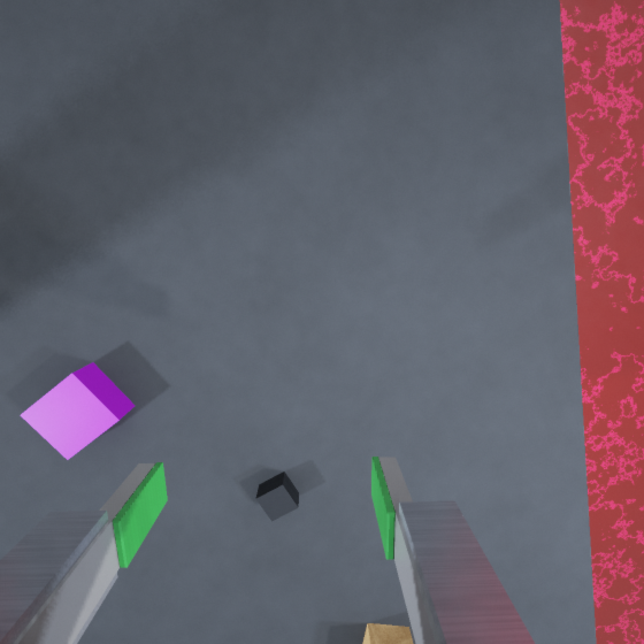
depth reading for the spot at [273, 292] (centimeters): 23.7
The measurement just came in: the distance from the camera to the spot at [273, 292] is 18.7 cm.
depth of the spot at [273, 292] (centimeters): 18.7
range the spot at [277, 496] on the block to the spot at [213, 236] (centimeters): 15.2
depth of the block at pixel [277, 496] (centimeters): 20
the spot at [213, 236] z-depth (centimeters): 18
